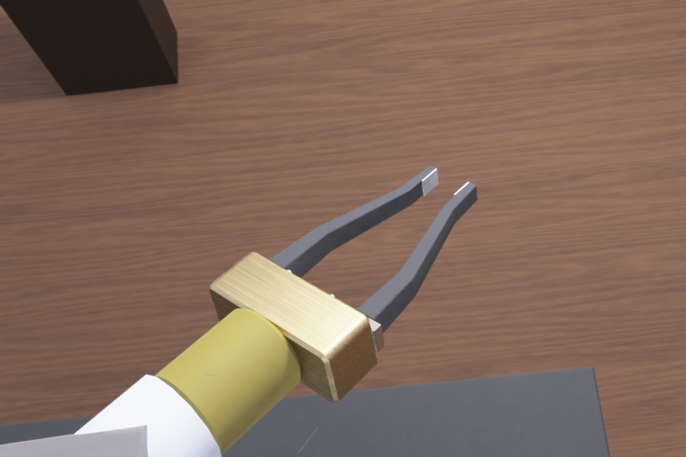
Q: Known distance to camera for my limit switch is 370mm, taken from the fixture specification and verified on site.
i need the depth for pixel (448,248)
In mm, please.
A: Around 1674mm.
